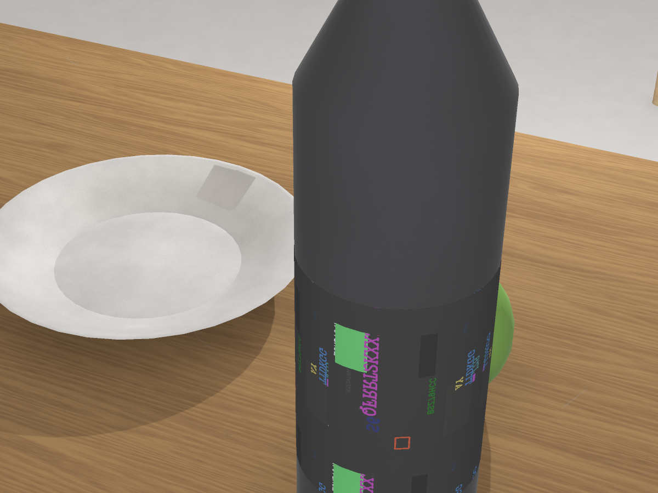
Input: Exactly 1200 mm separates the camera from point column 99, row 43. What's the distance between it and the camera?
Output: 1200 mm.
